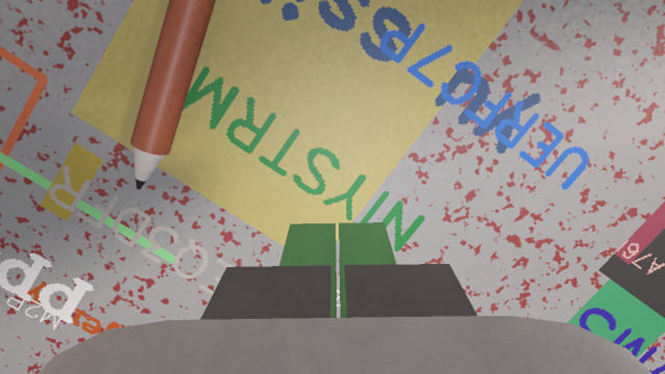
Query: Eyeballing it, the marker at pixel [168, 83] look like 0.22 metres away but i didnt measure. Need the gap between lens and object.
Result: 0.195 metres
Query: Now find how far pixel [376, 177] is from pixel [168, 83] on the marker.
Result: 0.099 metres
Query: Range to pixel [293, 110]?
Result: 0.216 metres
